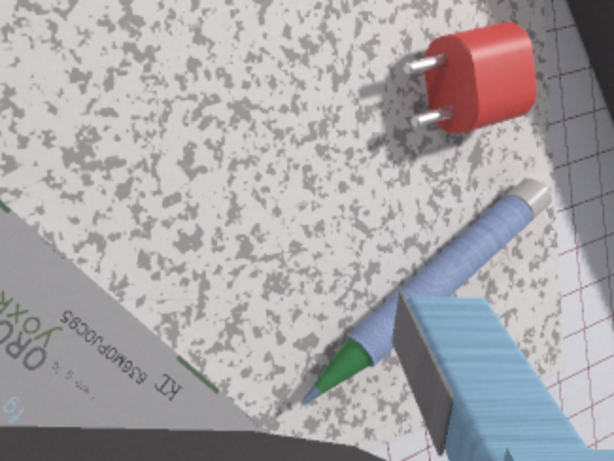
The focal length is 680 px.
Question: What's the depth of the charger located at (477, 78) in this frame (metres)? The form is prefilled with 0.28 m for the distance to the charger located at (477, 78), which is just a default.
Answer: 0.25 m.

